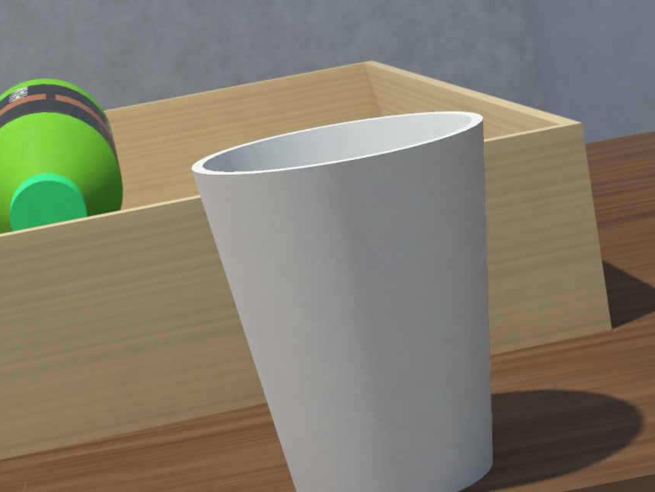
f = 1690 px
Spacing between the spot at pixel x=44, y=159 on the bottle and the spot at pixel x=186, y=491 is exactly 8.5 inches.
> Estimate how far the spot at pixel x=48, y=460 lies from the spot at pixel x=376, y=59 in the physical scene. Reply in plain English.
The spot at pixel x=376, y=59 and the spot at pixel x=48, y=460 are 147.8 inches apart.
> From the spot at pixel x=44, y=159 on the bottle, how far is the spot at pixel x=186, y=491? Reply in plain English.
A straight line from the spot at pixel x=44, y=159 on the bottle to the spot at pixel x=186, y=491 would be 8.5 inches long.
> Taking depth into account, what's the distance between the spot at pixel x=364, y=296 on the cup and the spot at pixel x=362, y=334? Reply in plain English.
In the real scene, the spot at pixel x=364, y=296 on the cup and the spot at pixel x=362, y=334 are separated by 0.4 inches, point to point.
